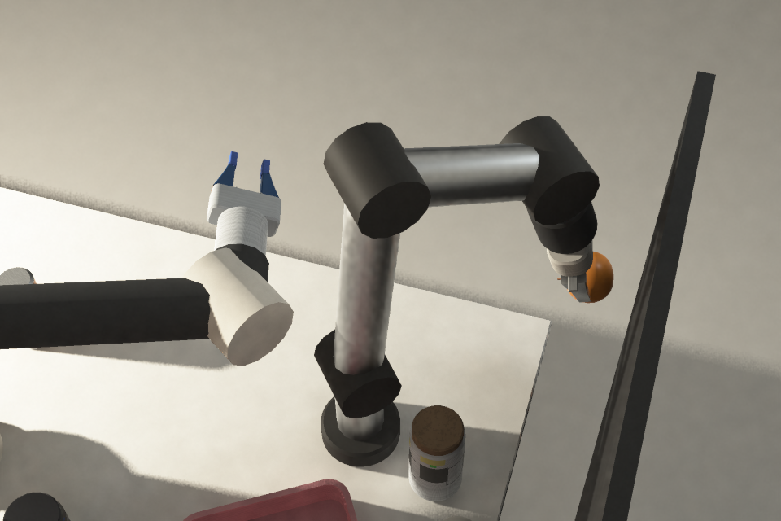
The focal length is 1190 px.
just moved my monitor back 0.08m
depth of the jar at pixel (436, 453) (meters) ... 1.46
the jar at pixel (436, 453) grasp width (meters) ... 0.07
